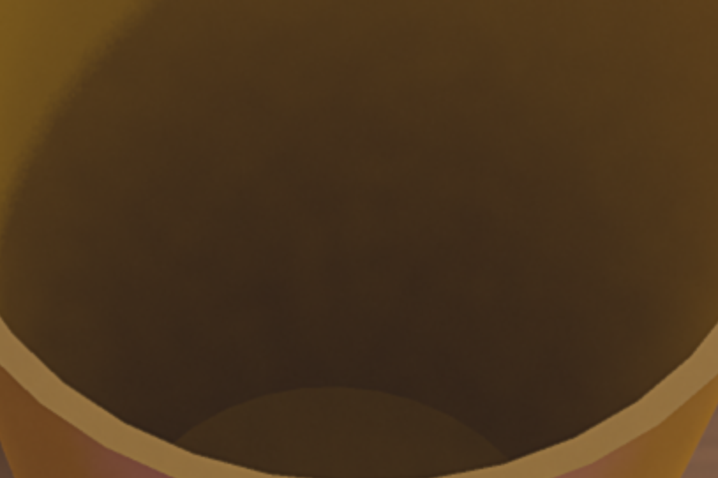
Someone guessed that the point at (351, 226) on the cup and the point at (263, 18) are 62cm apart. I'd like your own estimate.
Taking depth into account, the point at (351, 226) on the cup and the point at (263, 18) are 3.7cm apart.
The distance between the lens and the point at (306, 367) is 42.1cm.
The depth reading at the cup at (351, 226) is 40.2cm.
